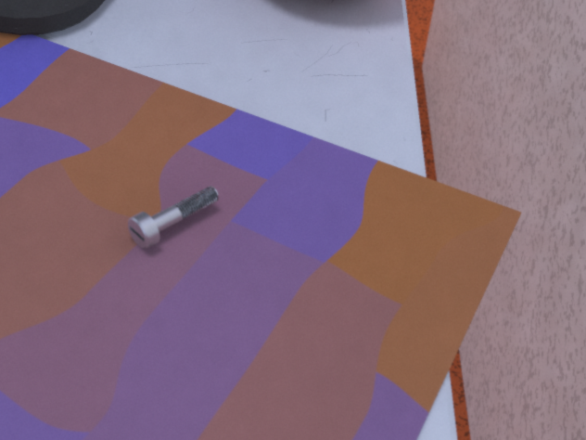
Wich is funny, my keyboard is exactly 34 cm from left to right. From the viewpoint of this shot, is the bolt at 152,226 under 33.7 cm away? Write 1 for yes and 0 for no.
1
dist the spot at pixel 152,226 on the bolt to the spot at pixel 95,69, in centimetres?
Approximately 8.8 cm.
